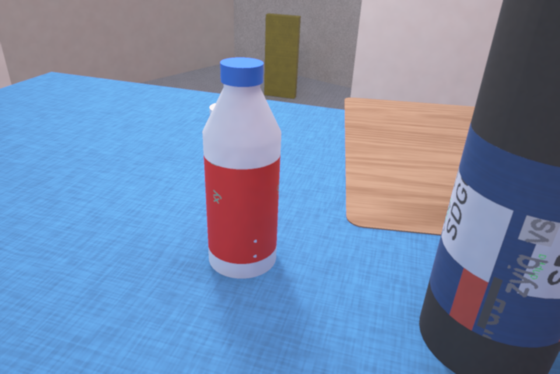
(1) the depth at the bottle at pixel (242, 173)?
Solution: 0.314 m.
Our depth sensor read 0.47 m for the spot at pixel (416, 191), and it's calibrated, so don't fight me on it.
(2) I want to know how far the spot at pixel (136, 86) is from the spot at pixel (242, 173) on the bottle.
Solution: 0.552 m.
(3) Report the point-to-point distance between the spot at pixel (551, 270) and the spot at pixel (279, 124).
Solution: 0.458 m.
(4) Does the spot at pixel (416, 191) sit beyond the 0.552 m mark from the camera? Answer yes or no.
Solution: No.
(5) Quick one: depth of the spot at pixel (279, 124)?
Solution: 0.634 m.
